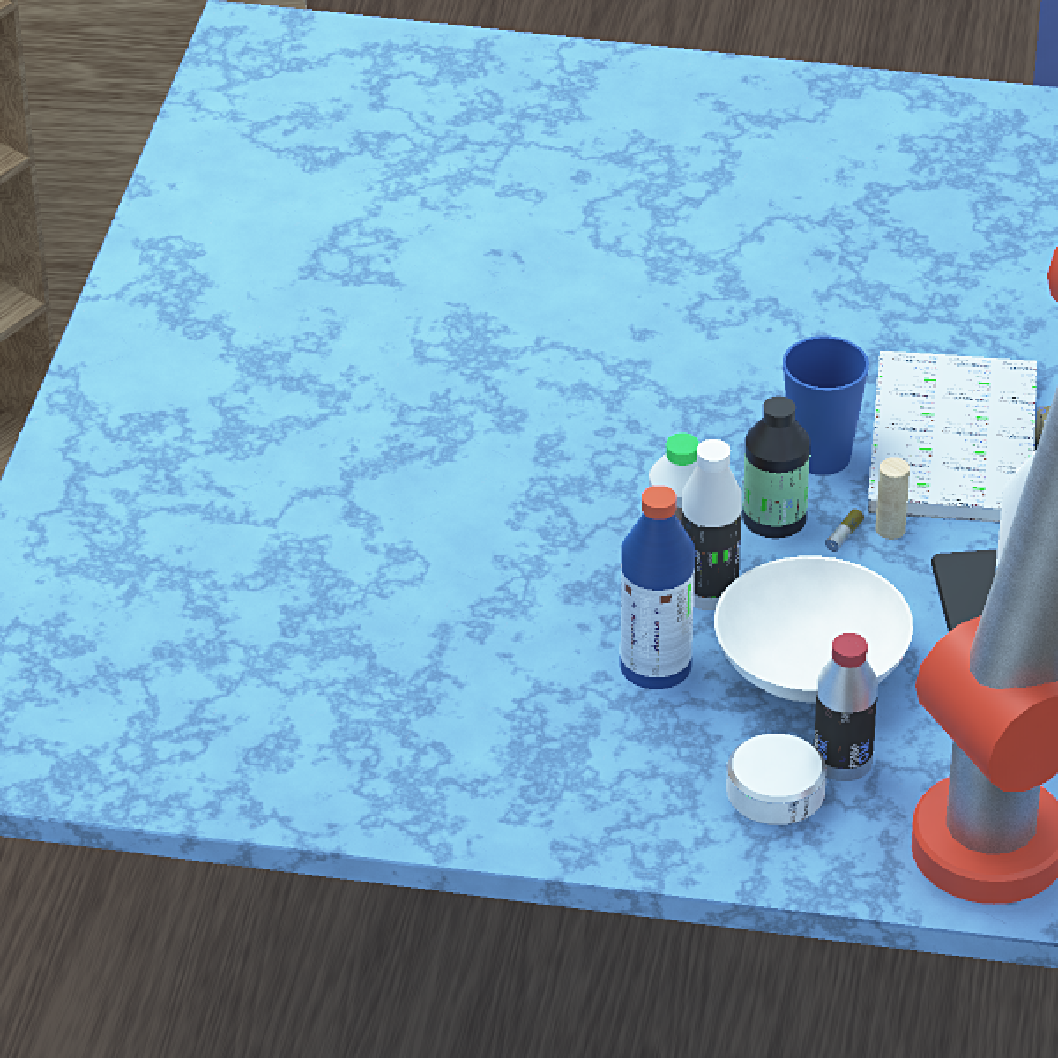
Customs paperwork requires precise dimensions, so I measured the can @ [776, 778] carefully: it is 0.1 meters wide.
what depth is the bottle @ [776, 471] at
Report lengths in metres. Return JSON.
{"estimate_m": 4.52}
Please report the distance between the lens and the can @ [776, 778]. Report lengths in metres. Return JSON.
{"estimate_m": 4.24}
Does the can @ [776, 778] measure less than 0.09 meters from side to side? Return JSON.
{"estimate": false}
